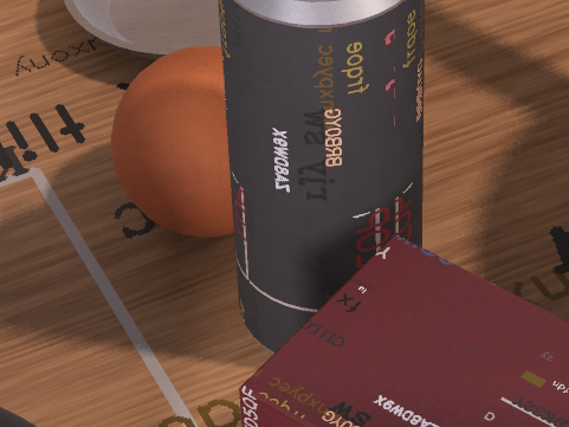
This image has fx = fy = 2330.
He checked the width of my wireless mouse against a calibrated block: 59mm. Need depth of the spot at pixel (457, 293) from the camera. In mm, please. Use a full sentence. Measured from the camera, the spot at pixel (457, 293) is 574mm away.
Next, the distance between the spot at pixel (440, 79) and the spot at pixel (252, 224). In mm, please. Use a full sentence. In the real scene, the spot at pixel (440, 79) and the spot at pixel (252, 224) are separated by 141mm, point to point.
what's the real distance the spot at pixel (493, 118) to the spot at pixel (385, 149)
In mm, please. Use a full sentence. Measured in 3D, the distance from the spot at pixel (493, 118) to the spot at pixel (385, 149) is 137mm.
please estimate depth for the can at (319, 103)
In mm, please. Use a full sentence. The range from the camera to the can at (319, 103) is 588mm.
